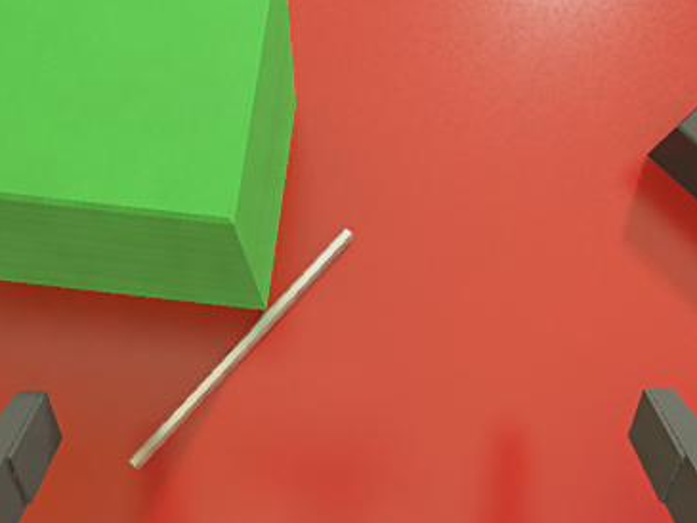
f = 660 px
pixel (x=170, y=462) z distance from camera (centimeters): 15.5
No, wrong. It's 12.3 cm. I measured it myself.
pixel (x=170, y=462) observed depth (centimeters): 12.3
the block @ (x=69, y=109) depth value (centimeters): 8.9
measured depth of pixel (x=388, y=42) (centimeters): 15.2
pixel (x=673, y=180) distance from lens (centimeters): 14.4
